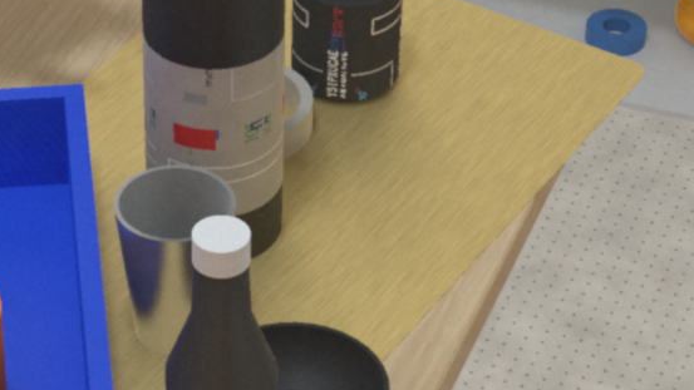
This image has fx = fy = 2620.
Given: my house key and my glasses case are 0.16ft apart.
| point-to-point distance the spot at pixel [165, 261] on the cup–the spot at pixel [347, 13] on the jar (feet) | 0.9 |
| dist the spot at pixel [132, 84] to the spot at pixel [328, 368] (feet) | 1.1 |
